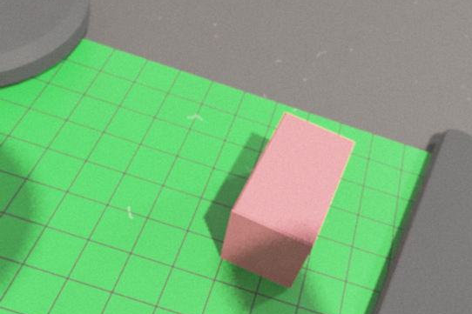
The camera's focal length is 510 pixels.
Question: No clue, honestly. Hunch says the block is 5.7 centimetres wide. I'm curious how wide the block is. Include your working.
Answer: Distance ≈ 18.5 cm
Edges: (247, 182), (324, 216)
Apparent size = √((324 - 247)² + (216 - 182)²) = 84 px
Real size = distance × apparent size / focal length = 18.5 × 84 / 510 = 3.0 cm
